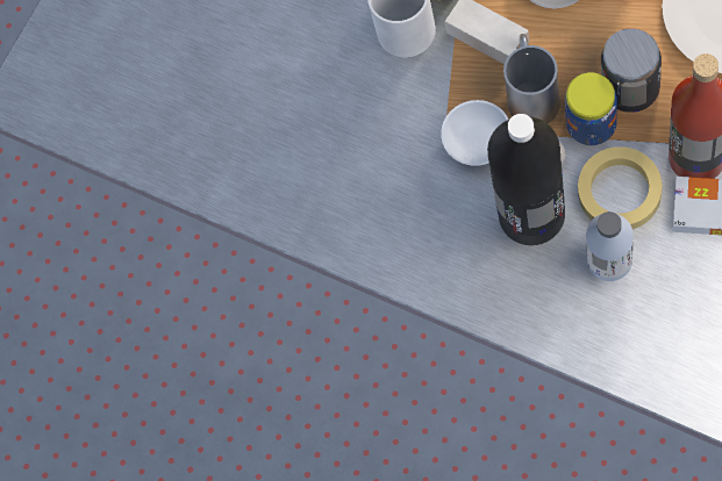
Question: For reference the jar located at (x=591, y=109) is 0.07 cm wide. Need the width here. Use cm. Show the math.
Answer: 0.07 cm can't be right, so I'll go by the picture.
Distance from the camera ≈ 259.9 cm
Edges: (565, 109), (616, 109)
Size in pixels = 616 - 565 = 51 px
Focal length ≈ 2030 px
Real size = distance from the camera · size in pixels / focal length = 259.9 · 51 / 2030 = 6.5 cm
